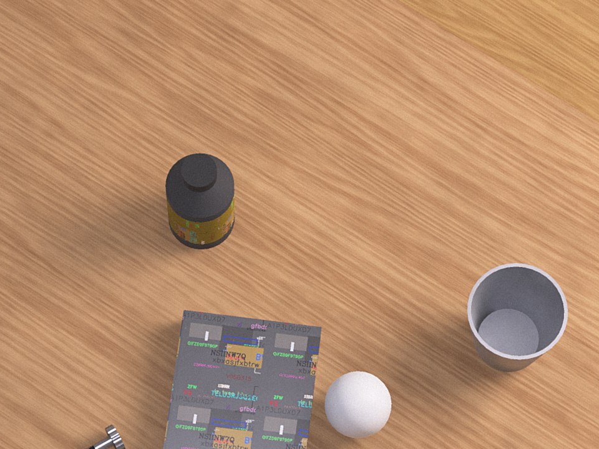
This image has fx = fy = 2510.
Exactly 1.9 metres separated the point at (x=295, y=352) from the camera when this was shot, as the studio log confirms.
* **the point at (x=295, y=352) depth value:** 1.9 metres
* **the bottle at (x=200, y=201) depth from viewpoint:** 1.87 metres
